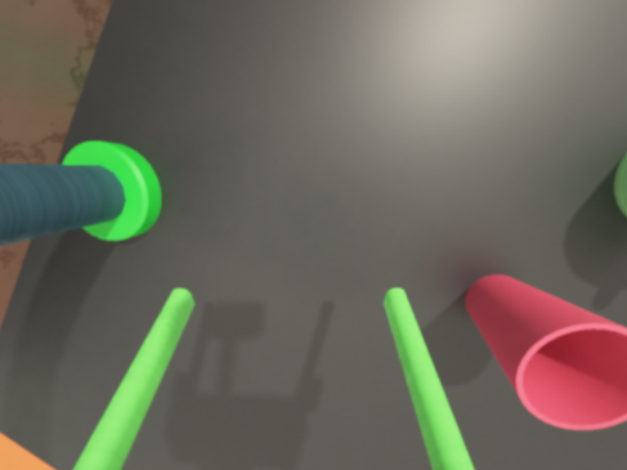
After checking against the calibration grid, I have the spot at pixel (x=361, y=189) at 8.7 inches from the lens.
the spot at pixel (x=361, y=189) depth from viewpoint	8.7 inches
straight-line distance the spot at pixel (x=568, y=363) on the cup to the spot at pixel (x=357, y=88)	9.7 inches
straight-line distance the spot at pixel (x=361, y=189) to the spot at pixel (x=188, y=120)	6.4 inches
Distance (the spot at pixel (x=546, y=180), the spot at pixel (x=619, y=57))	3.4 inches
